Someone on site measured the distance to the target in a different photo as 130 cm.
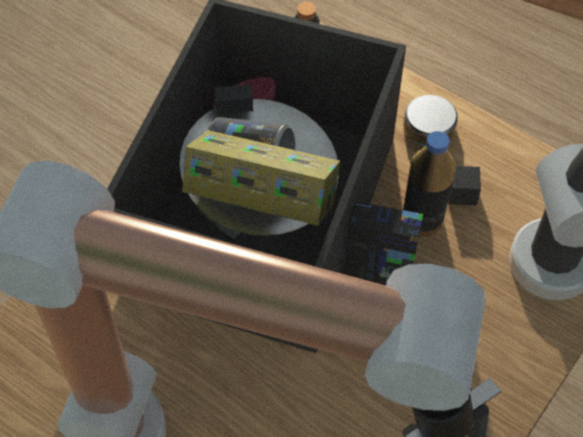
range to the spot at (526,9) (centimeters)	306
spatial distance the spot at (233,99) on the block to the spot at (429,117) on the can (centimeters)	34
